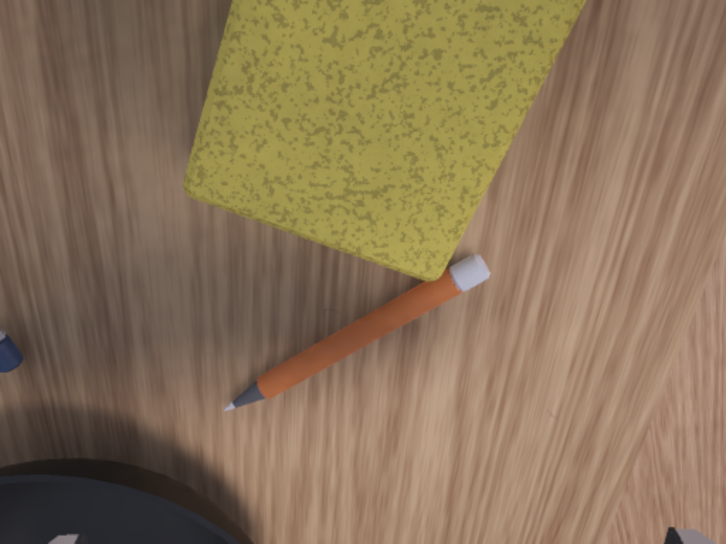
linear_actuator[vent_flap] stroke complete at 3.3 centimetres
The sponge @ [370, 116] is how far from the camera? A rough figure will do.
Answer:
The camera is 13 centimetres from the sponge @ [370, 116].
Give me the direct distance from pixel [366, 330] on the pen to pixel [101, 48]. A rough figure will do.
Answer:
That's roughly 11 centimetres.
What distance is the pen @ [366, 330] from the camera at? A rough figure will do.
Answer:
Depth: 19 centimetres.
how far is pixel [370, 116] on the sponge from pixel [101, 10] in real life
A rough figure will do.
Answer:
About 8 centimetres.
